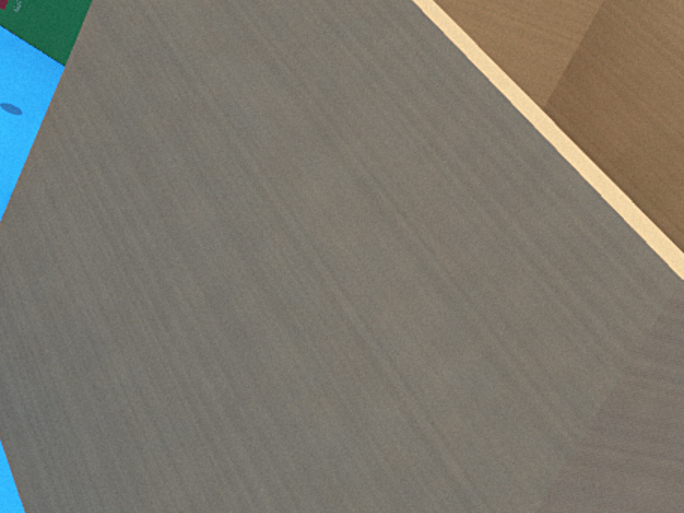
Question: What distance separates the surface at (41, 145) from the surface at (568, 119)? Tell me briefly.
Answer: The straight-line distance between the surface at (41, 145) and the surface at (568, 119) is 20.5 centimetres.

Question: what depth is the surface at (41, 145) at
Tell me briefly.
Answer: The surface at (41, 145) is at a depth of 55.9 centimetres.

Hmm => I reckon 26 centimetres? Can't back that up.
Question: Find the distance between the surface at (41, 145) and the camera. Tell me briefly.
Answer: The surface at (41, 145) sits 55.9 centimetres from the camera.

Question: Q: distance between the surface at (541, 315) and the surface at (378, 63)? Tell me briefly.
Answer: Straight-line distance, the surface at (541, 315) to the surface at (378, 63): 9.6 centimetres.

